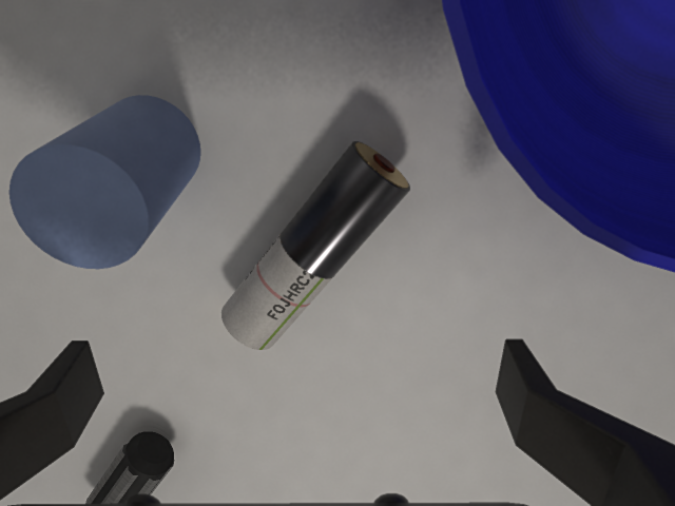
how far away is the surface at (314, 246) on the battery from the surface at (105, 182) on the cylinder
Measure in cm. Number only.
5.7
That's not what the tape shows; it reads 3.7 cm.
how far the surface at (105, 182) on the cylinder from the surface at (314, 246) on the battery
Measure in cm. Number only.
3.7
